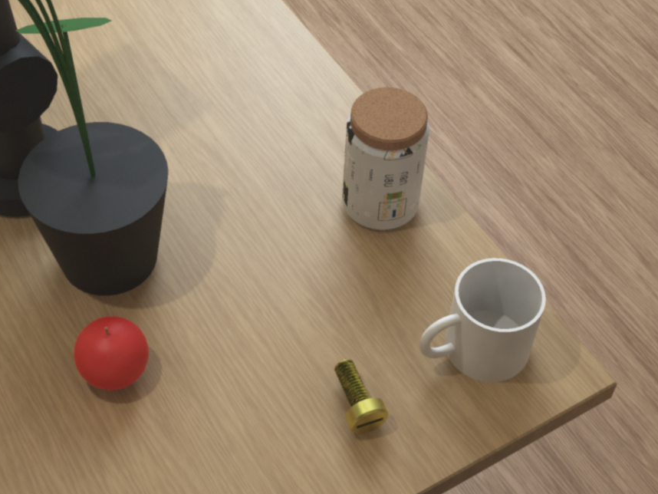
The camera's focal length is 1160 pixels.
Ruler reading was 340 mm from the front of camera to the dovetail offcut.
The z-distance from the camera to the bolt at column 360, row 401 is 1050 mm.
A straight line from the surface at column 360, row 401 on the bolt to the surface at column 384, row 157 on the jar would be 236 mm long.
